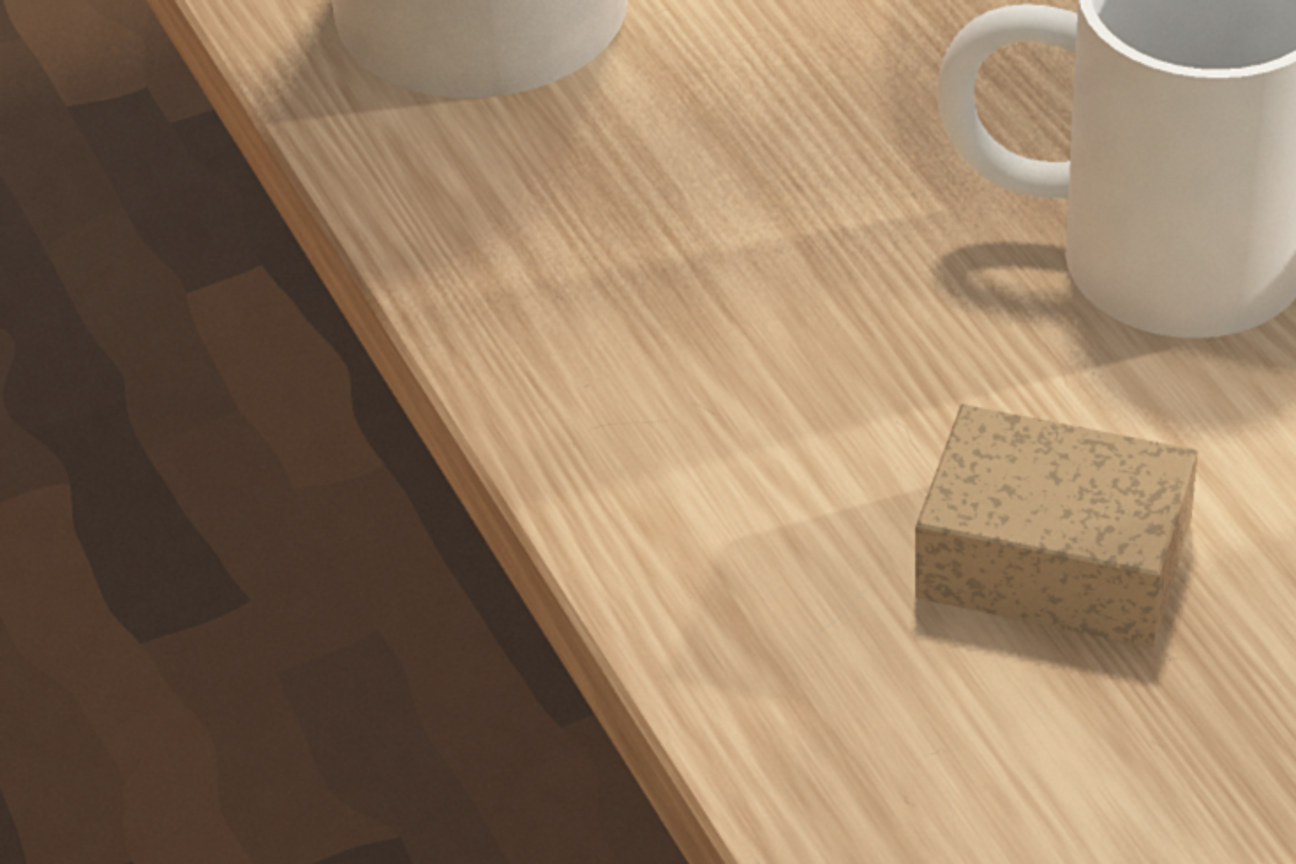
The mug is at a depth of 86.6 centimeters.
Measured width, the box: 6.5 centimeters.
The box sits 83.2 centimeters from the camera.
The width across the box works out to 6.5 centimeters.
